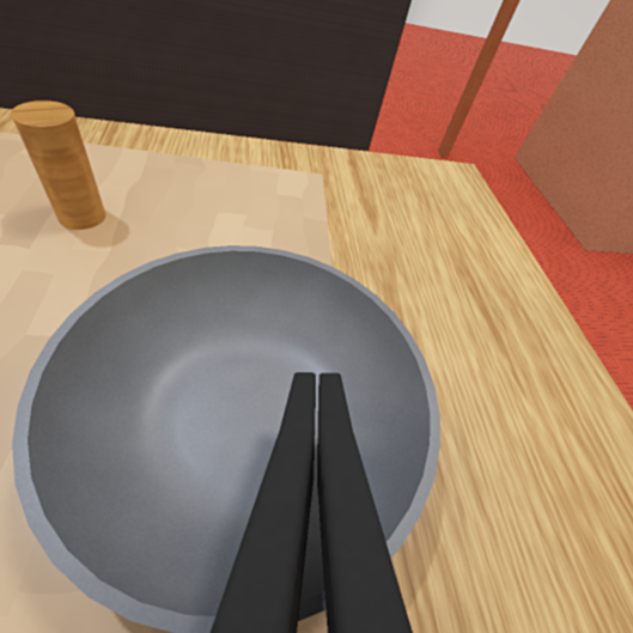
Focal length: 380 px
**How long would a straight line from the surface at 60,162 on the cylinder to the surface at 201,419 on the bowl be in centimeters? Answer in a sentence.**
I'd say 11.6 centimeters.

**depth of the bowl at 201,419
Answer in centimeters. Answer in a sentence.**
It's roughly 12.3 centimeters from the lens.

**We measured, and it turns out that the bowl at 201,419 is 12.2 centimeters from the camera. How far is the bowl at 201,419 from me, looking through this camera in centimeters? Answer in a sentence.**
It's 12.2 centimeters away.

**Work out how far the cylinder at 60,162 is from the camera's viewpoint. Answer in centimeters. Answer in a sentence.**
The camera is 14.7 centimeters from the cylinder at 60,162.

